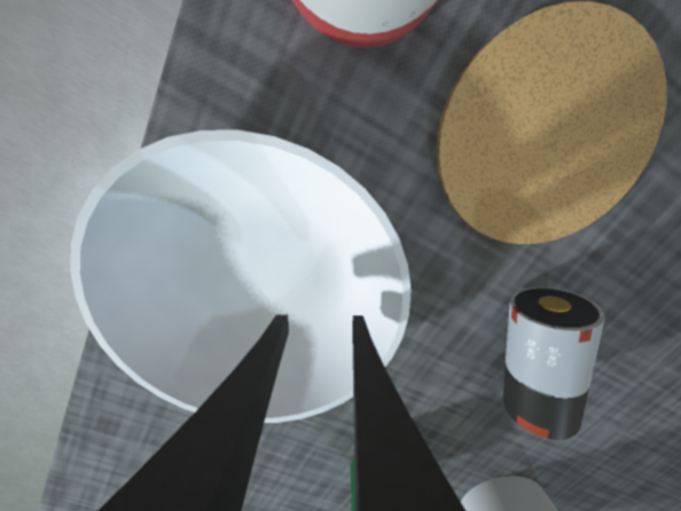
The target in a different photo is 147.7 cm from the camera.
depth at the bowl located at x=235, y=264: 12.6 cm.
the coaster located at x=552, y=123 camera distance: 10.4 cm.
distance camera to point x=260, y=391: 7.9 cm.
